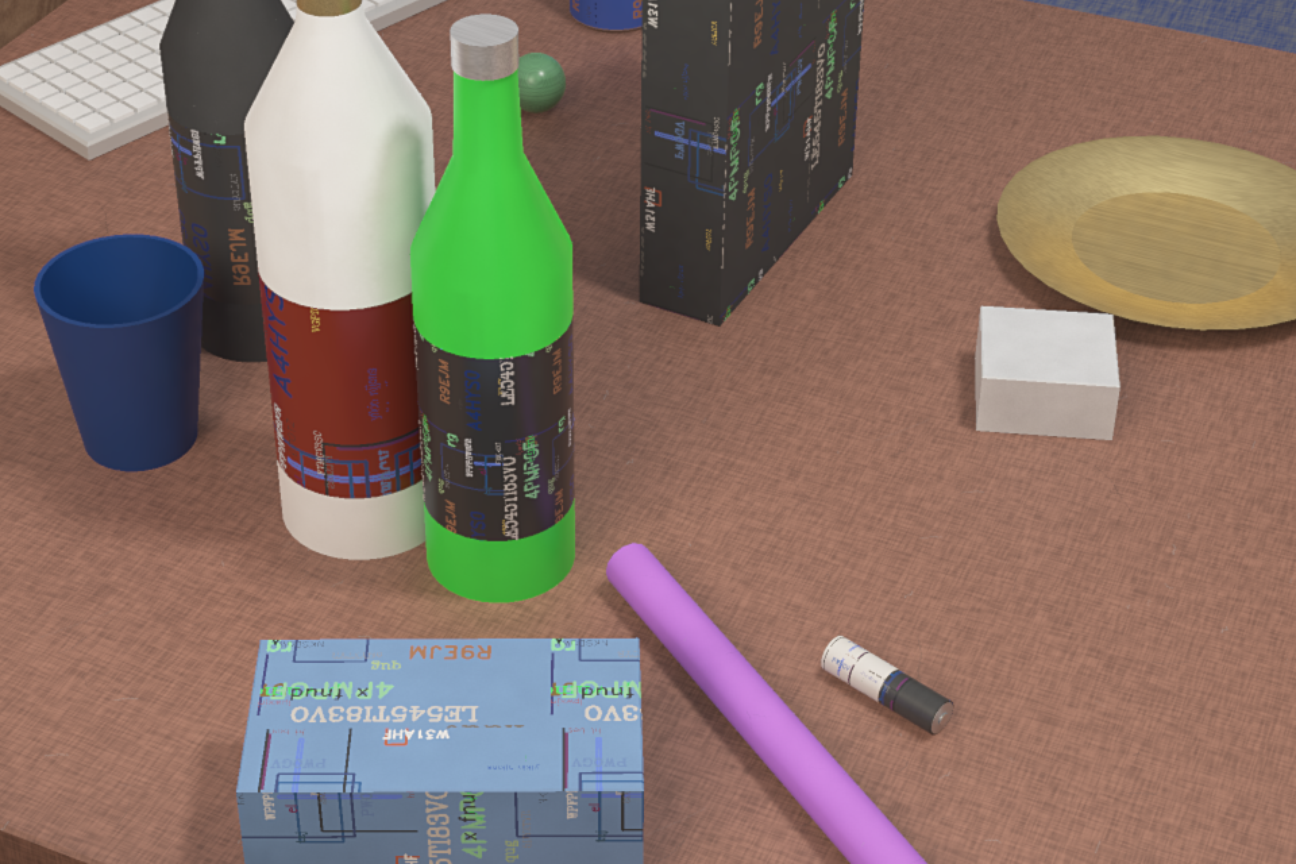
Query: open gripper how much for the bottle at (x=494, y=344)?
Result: 74 mm
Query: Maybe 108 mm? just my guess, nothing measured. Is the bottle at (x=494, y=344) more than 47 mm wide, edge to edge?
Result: yes
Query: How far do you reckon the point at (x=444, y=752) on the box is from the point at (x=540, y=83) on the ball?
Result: 646 mm
